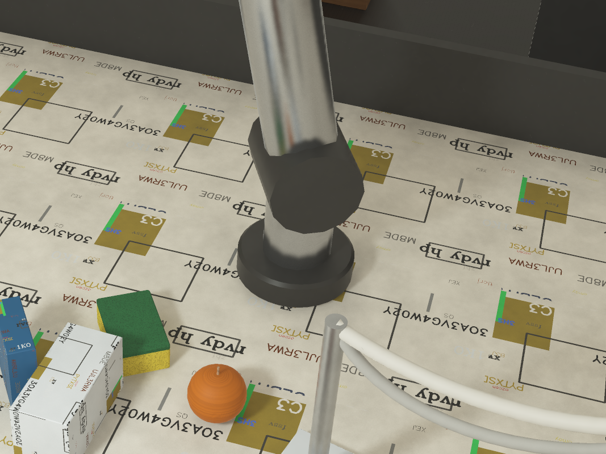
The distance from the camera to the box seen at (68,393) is 110 centimeters.
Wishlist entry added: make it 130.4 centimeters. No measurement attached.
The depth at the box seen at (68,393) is 110 centimeters.
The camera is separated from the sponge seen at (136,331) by 122.3 centimeters.
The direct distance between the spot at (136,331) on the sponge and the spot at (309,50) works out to 34.3 centimeters.
